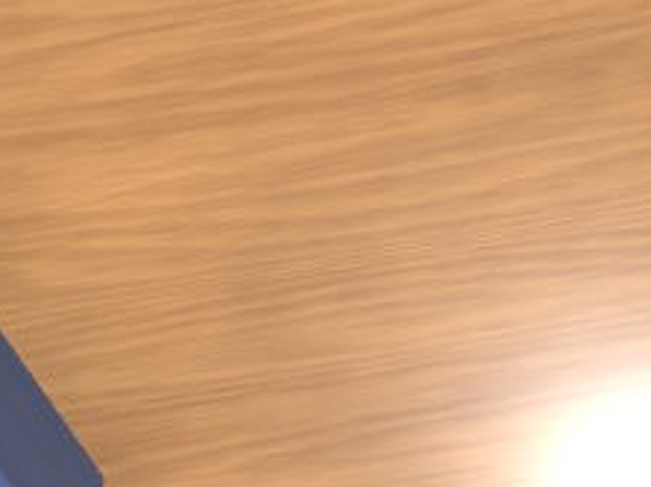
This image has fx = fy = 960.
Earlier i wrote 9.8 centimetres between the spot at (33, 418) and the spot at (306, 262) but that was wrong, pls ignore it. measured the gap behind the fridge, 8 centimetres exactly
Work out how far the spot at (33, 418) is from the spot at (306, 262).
Roughly 8.4 centimetres
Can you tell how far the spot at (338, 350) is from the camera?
Roughly 26.8 centimetres
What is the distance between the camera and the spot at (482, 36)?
Roughly 25.9 centimetres
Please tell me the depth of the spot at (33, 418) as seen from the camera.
Roughly 23.8 centimetres
